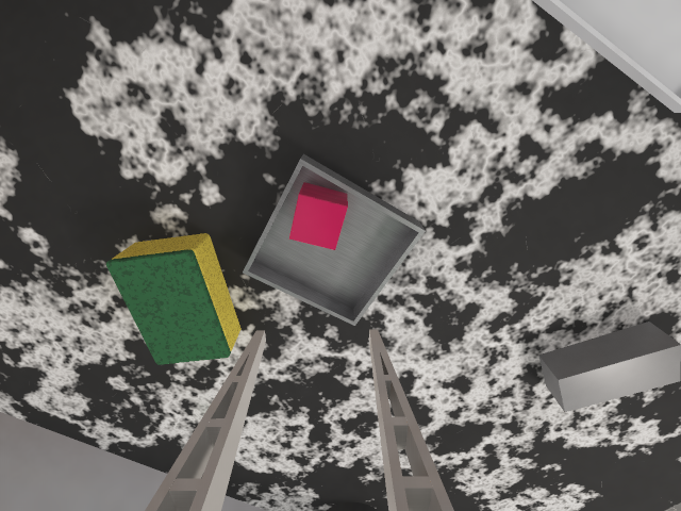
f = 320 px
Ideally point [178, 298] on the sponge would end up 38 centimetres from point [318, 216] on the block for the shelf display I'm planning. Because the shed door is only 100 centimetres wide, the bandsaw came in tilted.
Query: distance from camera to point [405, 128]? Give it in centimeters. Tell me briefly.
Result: 25 centimetres from the camera.
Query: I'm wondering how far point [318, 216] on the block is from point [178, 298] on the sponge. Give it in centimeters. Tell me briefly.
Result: They're about 13.9 centimetres apart.
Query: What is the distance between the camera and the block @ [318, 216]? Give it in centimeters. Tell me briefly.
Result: The camera is 24 centimetres from the block @ [318, 216].
